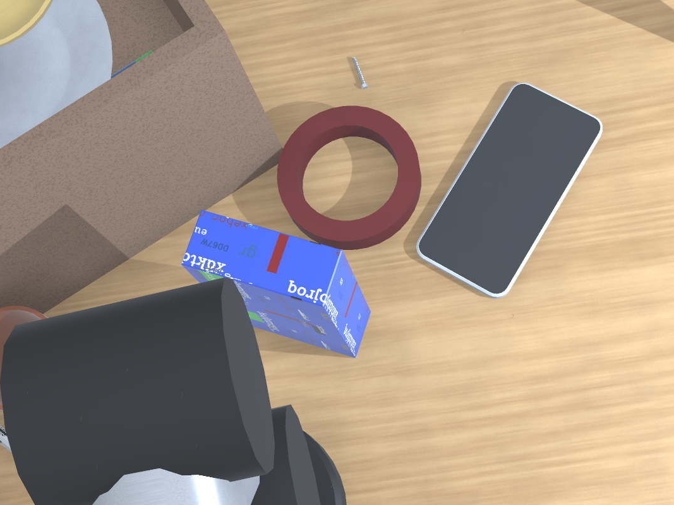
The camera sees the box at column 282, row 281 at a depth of 68.2 centimeters.
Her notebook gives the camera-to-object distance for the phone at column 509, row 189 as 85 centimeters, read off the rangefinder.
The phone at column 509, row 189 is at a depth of 85 centimeters.
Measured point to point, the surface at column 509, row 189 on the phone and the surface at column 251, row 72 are 22.9 centimeters apart.
